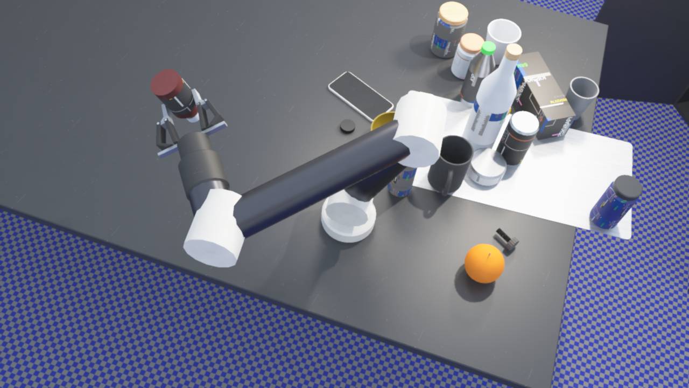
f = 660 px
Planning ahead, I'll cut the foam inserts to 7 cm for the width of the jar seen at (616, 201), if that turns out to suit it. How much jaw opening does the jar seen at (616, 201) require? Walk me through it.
Depth ≈ 135.0 cm
Edge pixels: (604, 192), (627, 211)
Size in the image = √((627 − 604)² + (211 − 192)²) = 30 px
Actual size = depth × size in the image / focal length = 135.0 × 30 / 660 = 6.1 cm
